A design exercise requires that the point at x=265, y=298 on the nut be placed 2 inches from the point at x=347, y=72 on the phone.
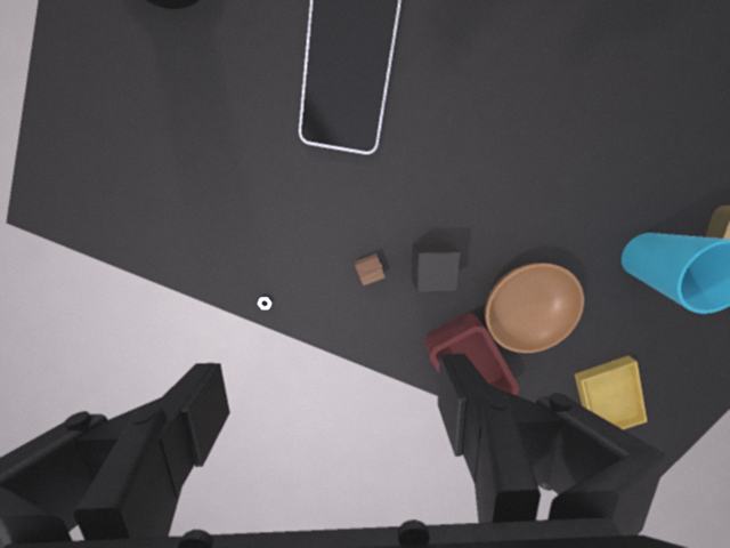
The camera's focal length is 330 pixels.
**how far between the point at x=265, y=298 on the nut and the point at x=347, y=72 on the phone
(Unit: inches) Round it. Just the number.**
9

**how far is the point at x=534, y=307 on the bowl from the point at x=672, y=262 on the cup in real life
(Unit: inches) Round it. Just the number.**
5

